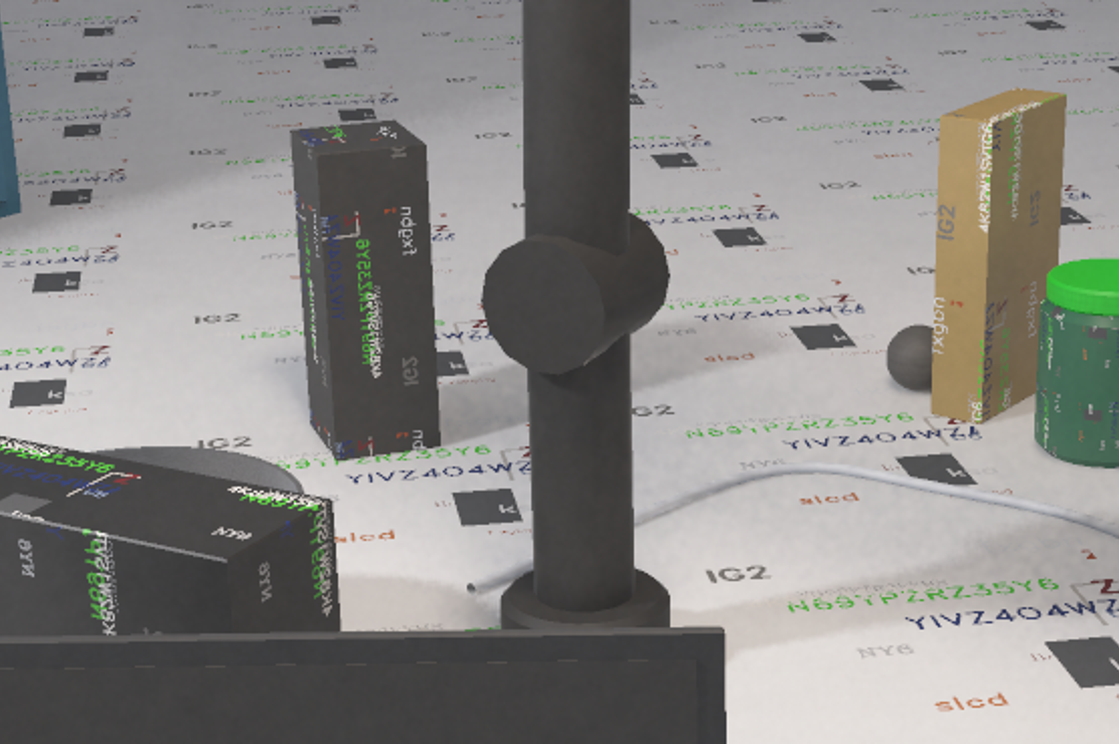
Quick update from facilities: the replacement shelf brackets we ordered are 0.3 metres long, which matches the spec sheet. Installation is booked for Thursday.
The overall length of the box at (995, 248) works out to 0.2 metres.
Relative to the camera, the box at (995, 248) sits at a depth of 1.45 metres.
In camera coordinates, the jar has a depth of 1.39 metres.
